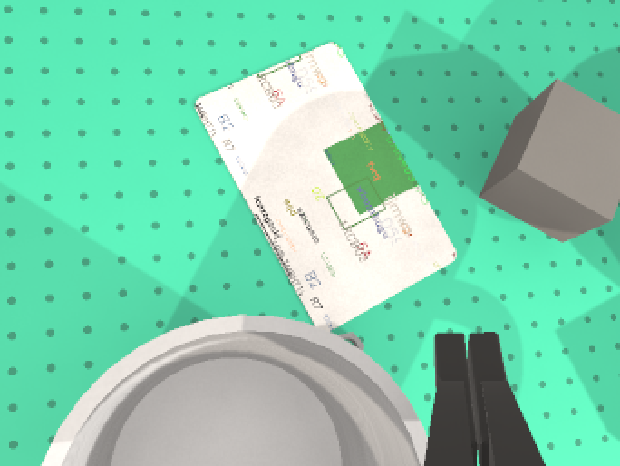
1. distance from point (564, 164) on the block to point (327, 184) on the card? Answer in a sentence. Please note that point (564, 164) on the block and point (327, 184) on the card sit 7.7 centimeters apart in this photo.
It comes to 7.7 centimeters.
